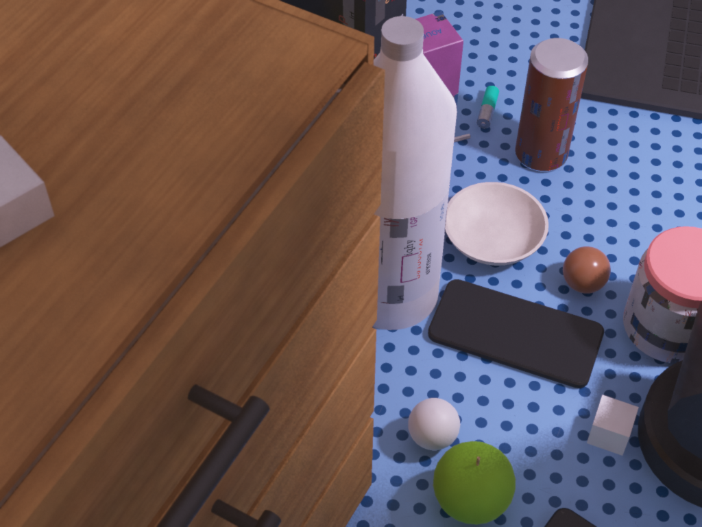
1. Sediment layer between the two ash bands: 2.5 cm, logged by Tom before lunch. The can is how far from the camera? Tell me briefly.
109.5 cm, roughly.
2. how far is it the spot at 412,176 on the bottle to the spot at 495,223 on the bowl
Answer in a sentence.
The distance is about 25 cm.
